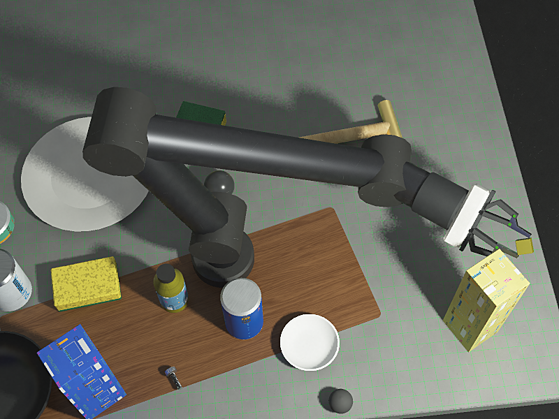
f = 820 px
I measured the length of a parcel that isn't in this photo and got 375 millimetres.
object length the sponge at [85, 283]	115 millimetres
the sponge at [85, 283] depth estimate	1431 millimetres
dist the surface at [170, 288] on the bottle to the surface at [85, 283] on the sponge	174 millimetres
